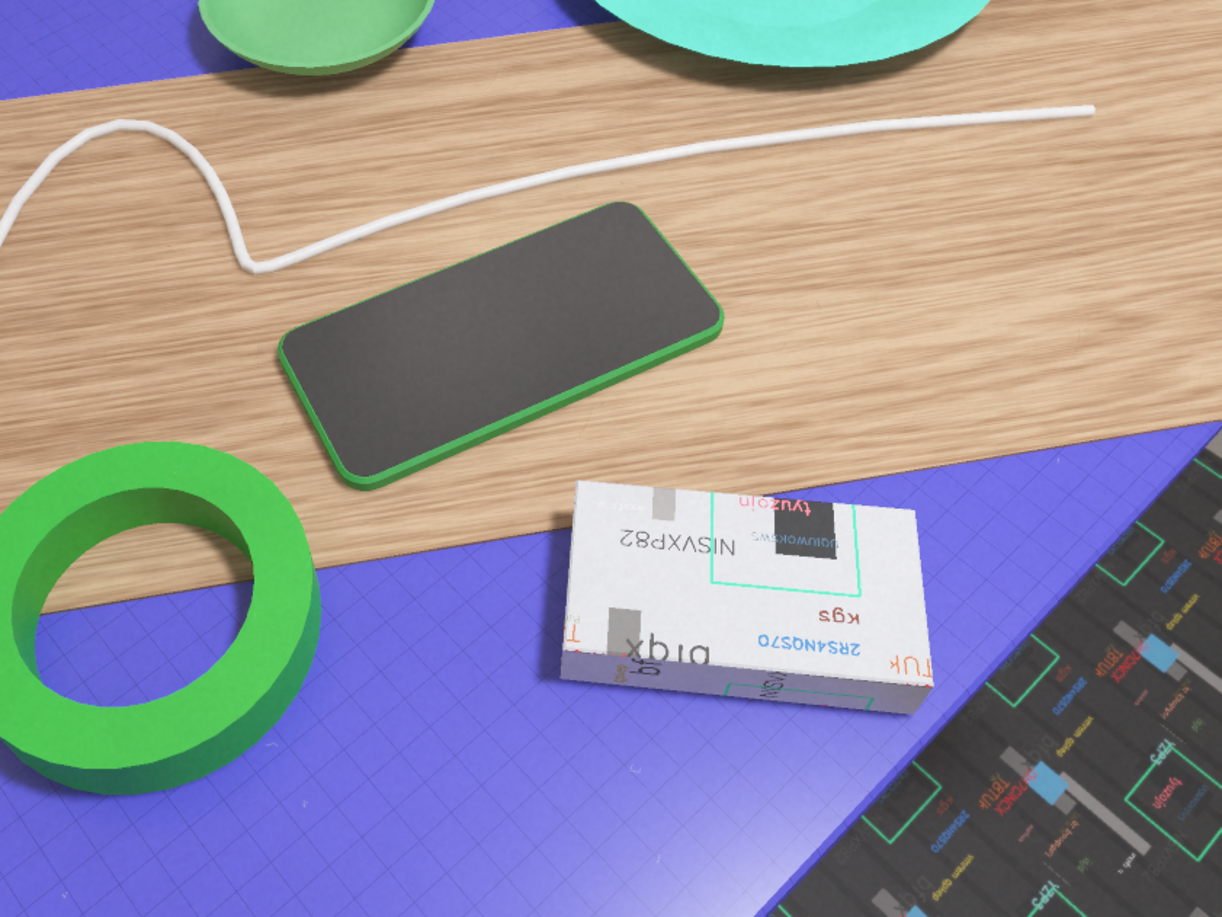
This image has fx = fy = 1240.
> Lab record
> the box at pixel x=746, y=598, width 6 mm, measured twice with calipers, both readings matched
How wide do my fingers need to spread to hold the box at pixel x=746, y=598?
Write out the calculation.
6 mm can't be right, so I'll go by the picture.
Distance: about 39.7 cm
Opposite edges: (744, 696), (762, 498)
Apparent span = sqrt((762 - 744)^2 + (696 - 498)^2) = 199 px
True span = distance * apparent span / focal length = 39.7 * 199 / 1240 = 6.4 cm
